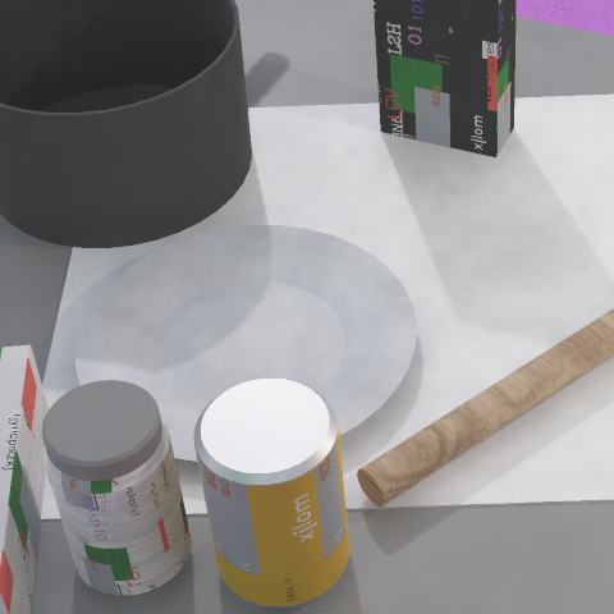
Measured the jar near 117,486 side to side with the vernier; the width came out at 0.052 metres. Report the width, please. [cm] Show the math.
Real size = 5.2 cm (your figure)
Answer: 5.2 cm
